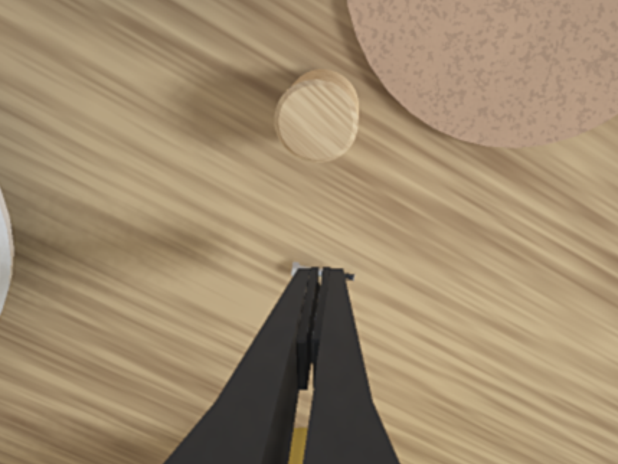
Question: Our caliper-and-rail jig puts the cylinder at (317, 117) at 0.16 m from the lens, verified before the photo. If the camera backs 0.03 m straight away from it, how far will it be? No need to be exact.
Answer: 0.19 m

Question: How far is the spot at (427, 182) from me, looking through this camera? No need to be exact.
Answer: 0.2 m

